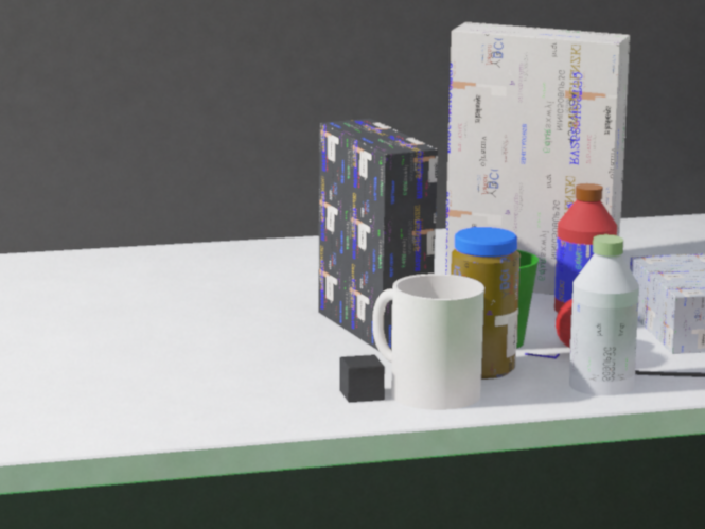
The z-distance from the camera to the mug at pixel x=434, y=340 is 228 cm.
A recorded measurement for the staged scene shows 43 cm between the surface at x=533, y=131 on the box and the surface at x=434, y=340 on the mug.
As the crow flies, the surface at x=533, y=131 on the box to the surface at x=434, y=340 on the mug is 43 cm.
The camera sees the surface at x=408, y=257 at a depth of 243 cm.
